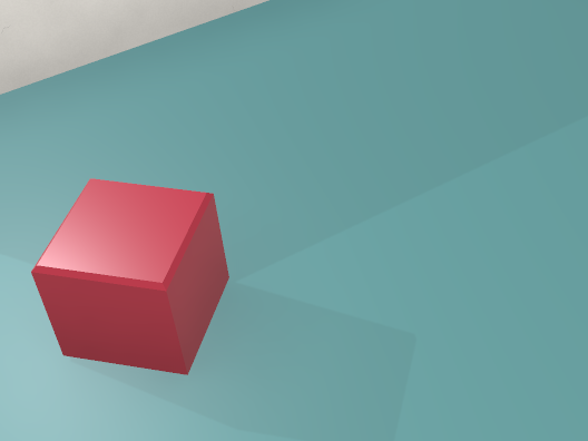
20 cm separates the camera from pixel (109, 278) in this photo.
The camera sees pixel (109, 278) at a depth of 20 cm.
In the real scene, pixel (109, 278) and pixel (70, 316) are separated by 2 cm, point to point.
